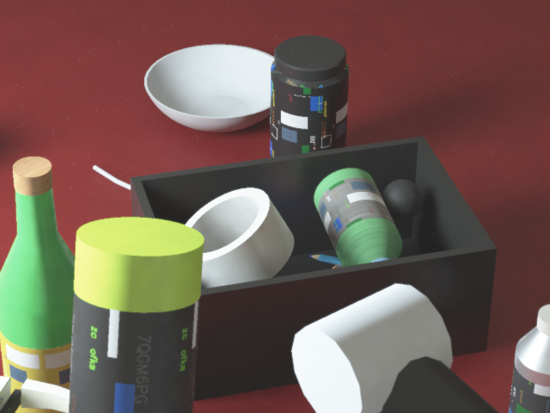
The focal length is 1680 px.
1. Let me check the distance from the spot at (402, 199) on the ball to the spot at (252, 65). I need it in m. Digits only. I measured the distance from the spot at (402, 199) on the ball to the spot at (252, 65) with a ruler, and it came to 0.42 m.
0.42
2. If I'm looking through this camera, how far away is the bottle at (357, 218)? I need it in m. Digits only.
1.583
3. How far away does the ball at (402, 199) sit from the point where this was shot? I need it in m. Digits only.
1.625
